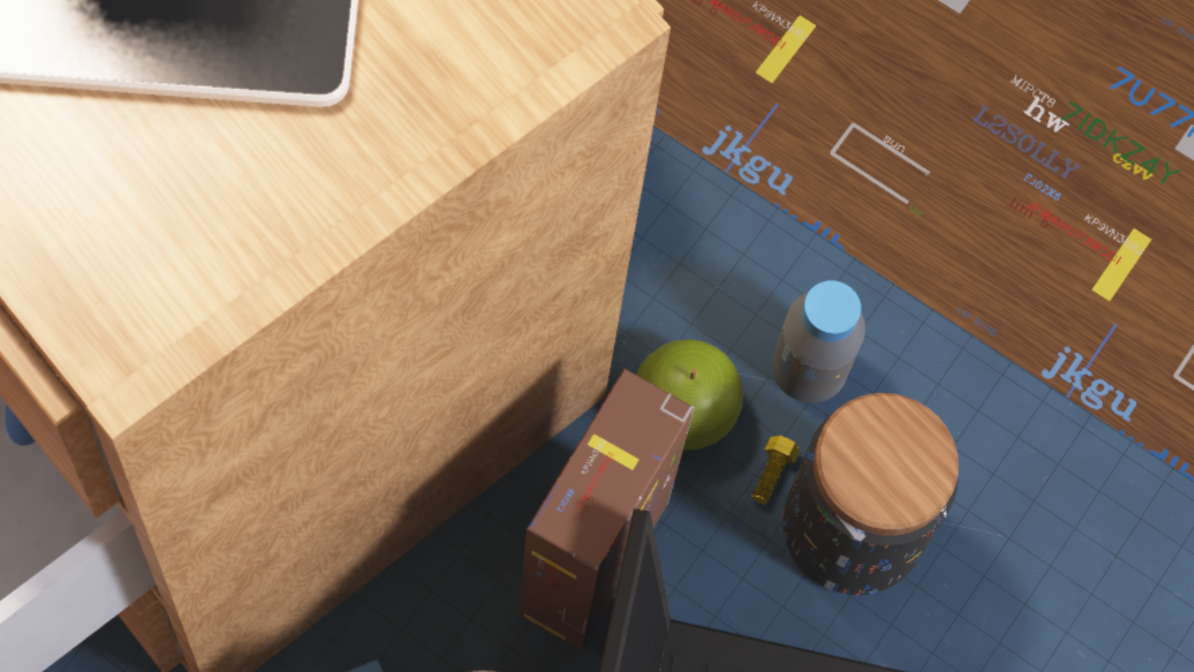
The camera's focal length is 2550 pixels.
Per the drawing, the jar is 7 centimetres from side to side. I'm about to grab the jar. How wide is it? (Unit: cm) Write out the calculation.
Physical size = 7.0 cm (from the question)
So the width is 7.0 cm.
